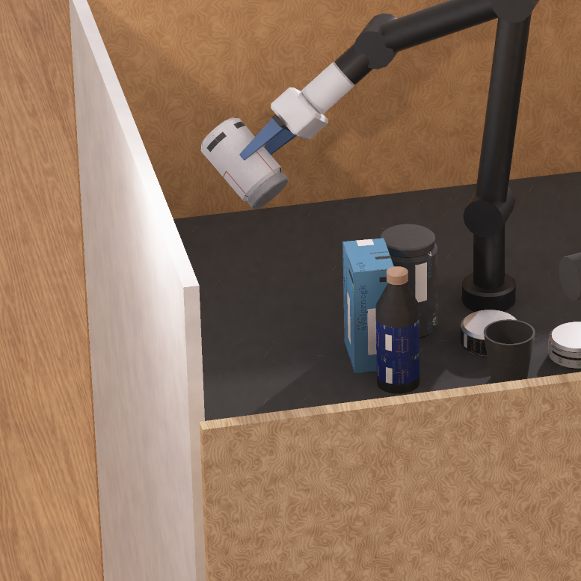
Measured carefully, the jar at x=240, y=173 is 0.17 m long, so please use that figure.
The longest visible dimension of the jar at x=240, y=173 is 0.17 m.
